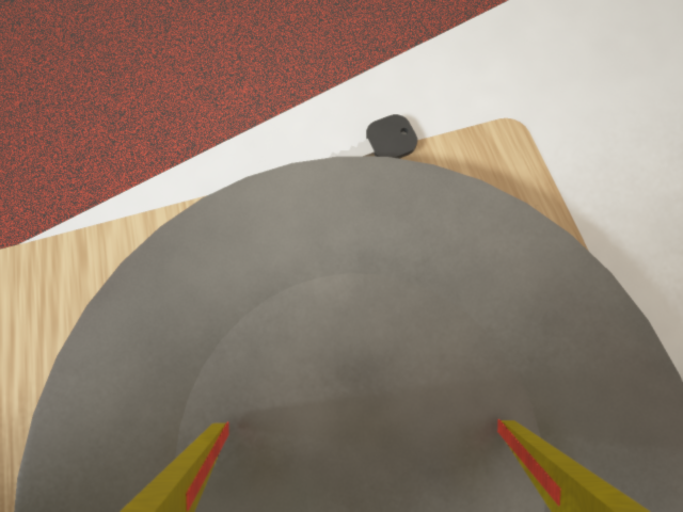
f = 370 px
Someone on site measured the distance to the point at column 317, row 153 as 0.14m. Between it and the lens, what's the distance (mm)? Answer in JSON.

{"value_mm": 140}

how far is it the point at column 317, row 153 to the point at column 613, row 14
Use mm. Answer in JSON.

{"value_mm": 137}

